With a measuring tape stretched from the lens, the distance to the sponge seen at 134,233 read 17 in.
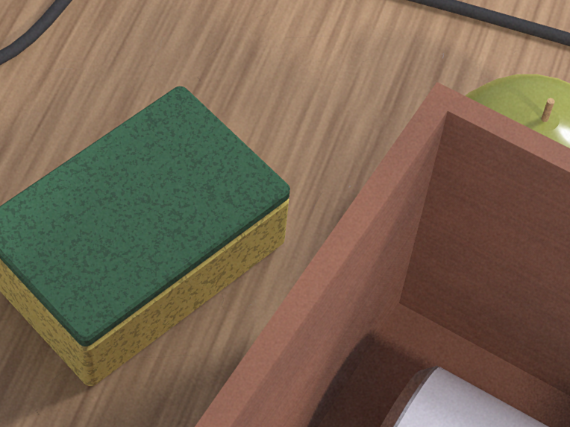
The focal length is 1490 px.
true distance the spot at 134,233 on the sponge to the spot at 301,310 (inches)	4.1
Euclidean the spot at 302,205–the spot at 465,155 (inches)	4.1
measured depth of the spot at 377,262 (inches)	15.4
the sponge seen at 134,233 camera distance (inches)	17
